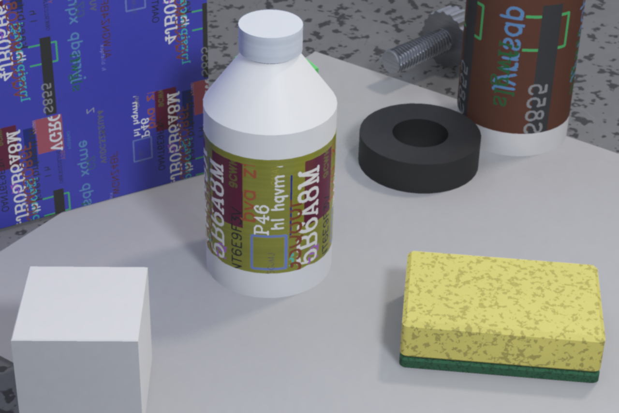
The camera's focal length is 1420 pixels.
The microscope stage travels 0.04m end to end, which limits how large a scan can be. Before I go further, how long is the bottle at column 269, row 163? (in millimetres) Roughly 143 millimetres at its longest.
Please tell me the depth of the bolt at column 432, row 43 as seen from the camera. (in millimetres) 891 millimetres or so.
